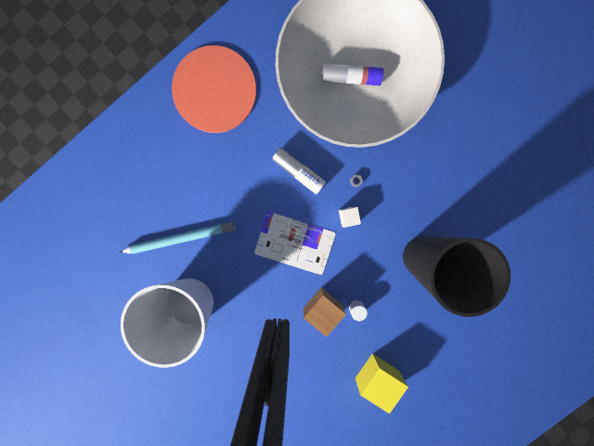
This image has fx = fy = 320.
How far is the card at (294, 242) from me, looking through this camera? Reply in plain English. The card at (294, 242) is at a depth of 38 centimetres.
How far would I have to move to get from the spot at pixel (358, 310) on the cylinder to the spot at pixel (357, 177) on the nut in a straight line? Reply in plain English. Straight-line distance, the spot at pixel (358, 310) on the cylinder to the spot at pixel (357, 177) on the nut: 15.4 centimetres.
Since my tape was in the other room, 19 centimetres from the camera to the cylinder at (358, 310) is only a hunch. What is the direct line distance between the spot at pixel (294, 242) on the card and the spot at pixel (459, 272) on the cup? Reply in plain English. The segment joining the spot at pixel (294, 242) on the card and the spot at pixel (459, 272) on the cup has a length of 18.3 centimetres.
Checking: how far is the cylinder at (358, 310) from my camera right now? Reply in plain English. The z-distance from the camera to the cylinder at (358, 310) is 36.5 centimetres.
